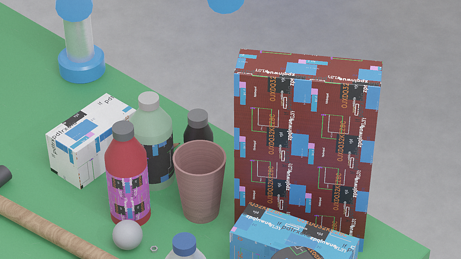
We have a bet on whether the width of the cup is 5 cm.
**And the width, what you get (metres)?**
About 0.07 metres.

